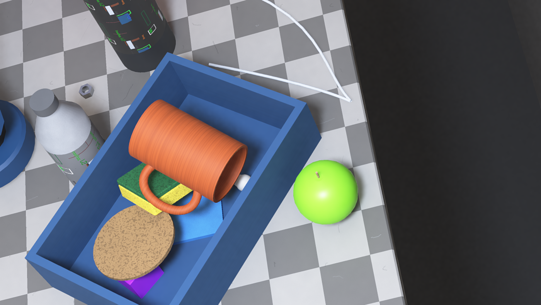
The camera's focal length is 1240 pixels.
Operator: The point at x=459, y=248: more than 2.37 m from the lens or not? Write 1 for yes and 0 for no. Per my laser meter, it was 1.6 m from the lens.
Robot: 0
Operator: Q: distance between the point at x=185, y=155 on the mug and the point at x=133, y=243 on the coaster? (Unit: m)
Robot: 0.1
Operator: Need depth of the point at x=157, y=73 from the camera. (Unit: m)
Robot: 1.13
